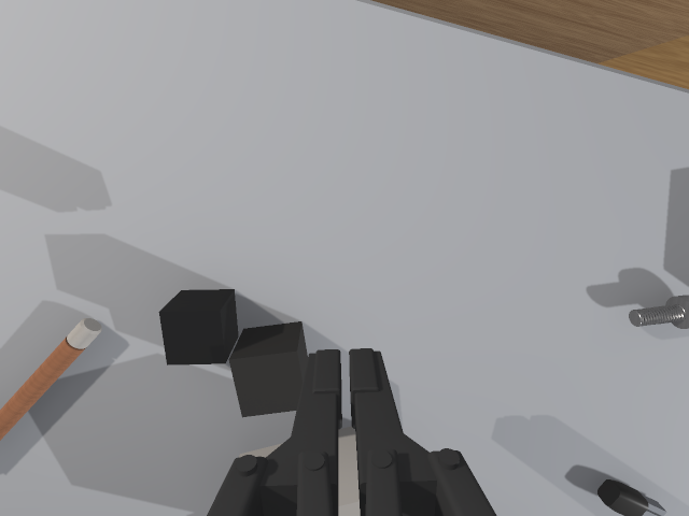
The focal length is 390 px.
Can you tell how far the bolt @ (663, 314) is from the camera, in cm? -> 17.5 cm.
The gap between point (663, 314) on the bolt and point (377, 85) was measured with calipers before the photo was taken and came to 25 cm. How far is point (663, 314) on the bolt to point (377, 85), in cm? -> 25 cm.
